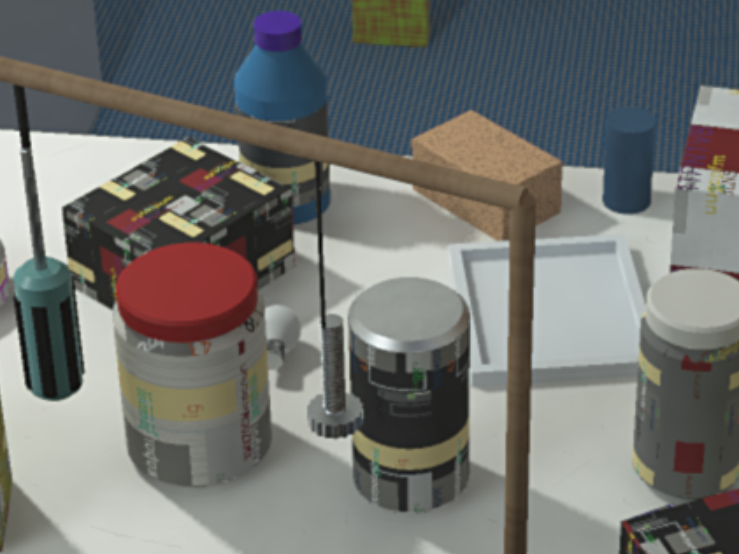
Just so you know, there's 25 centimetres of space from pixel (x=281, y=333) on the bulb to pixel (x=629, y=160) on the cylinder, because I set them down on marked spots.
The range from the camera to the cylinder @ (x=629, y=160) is 137 centimetres.
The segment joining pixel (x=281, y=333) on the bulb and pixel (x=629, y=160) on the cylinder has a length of 25 centimetres.
